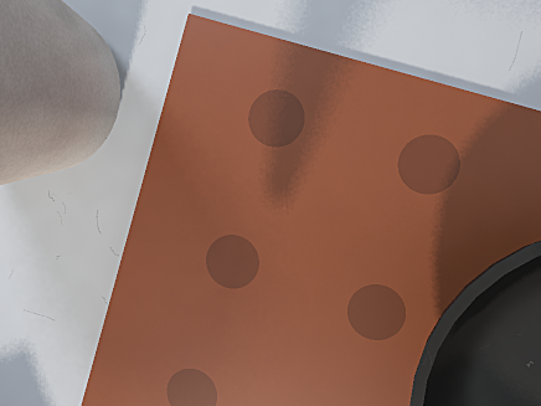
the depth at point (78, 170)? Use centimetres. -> 15.6cm or so.
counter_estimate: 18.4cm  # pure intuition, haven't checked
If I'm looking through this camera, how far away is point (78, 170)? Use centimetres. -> Its depth is about 15.6cm.
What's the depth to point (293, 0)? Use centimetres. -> Roughly 14.1cm.
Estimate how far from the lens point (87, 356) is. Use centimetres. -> Roughly 16.1cm from the viewpoint.
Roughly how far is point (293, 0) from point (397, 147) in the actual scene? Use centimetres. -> Close to 5.3cm.
